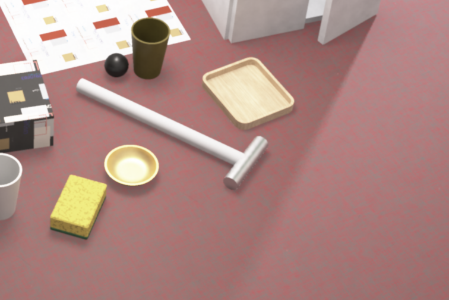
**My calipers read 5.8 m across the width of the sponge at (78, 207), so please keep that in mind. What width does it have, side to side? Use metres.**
It looks closer to 0.07 m, so I'd double-check that 5.8 m.

